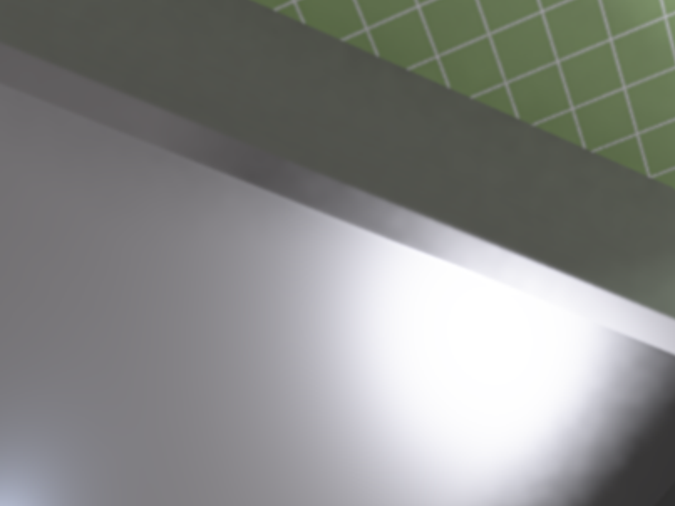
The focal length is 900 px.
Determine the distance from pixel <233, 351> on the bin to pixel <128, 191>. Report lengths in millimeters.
45 millimetres

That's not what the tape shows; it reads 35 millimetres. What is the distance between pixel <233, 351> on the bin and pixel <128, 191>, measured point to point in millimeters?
35 millimetres

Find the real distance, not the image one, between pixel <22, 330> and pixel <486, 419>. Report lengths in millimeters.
86 millimetres

